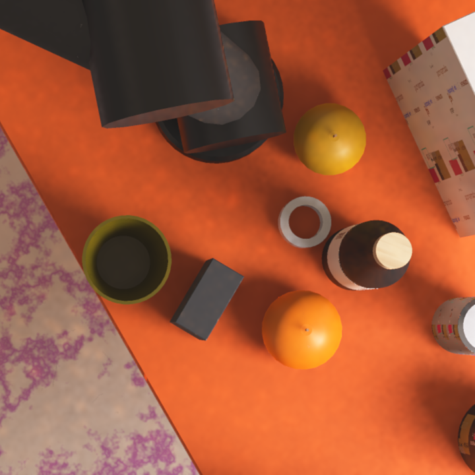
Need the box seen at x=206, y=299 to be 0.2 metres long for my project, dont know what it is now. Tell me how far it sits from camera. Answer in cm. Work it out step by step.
Physical size ≈ 6.9 cm
Endpoints: (187, 332), (226, 266)
Apparent size = √((226 − 187)² + (332 − 266)²) = 77 px
Focal length ≈ 2090 px
Depth = focal length × physical size / apparent size = 2090 × 6.9 / 77 = 187.3 cm
